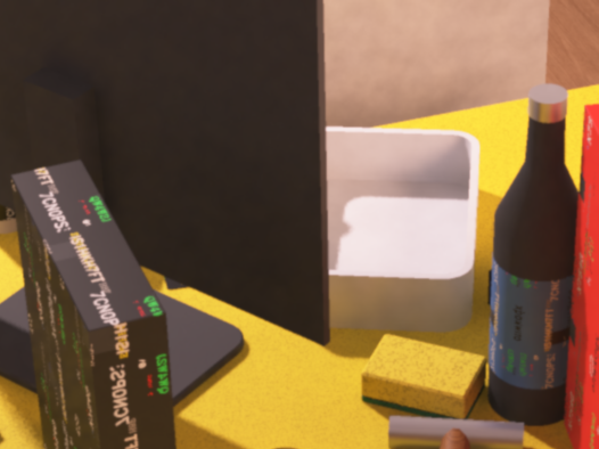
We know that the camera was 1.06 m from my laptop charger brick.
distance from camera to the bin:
2.02 m
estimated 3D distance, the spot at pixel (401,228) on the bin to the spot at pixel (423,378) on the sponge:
0.27 m
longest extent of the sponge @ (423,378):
0.1 m
